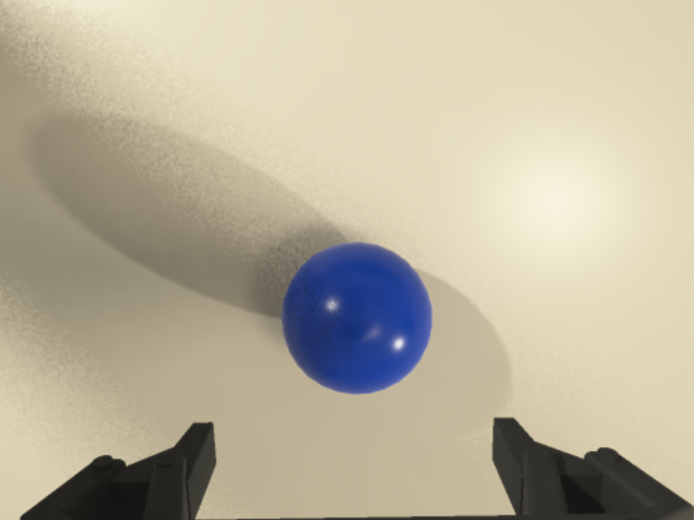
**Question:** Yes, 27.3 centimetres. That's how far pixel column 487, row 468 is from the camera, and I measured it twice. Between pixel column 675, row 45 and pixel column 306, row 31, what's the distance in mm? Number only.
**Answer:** 149

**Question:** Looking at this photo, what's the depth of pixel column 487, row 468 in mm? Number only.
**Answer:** 273

